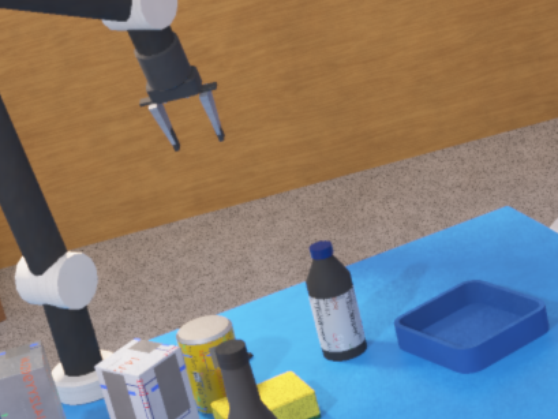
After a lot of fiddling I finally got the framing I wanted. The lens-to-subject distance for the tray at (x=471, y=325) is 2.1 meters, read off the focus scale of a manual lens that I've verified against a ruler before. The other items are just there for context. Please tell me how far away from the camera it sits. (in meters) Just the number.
2.1
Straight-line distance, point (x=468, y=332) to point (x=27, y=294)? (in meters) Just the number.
0.6
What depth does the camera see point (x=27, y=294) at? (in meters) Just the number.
2.1
